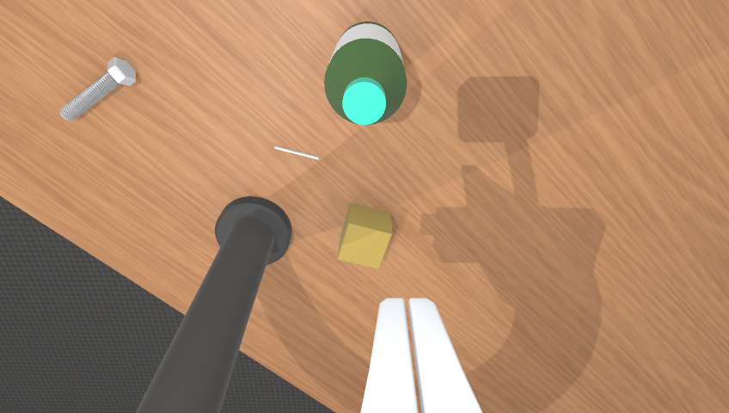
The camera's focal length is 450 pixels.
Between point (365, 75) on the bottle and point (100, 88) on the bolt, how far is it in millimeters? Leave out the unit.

303

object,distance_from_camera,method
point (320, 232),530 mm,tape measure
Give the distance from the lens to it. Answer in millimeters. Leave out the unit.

530

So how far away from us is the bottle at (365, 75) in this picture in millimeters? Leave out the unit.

304

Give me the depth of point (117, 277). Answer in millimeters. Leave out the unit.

1654

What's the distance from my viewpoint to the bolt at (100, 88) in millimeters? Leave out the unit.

434

